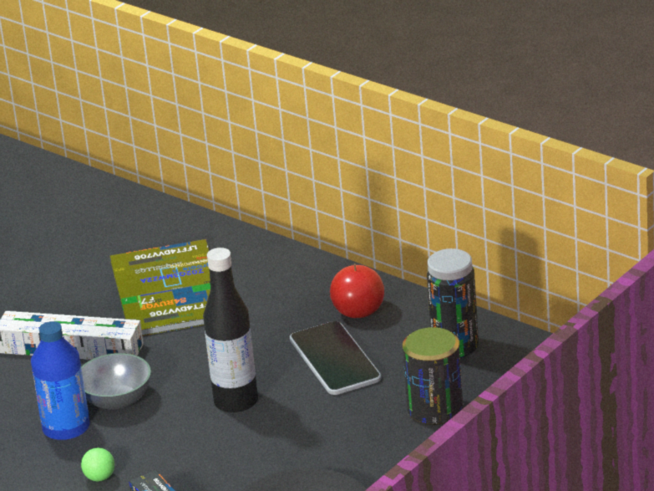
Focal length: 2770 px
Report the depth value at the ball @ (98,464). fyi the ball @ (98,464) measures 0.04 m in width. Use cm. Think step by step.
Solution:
Actual size = 4.0 cm, as given
Edge pixels: (81, 464), (114, 464)
Size in pixels = 114 - 81 = 33 px
Depth = focal length * actual size / size in pixels = 2770 * 4.0 / 33 = 335.8 cm
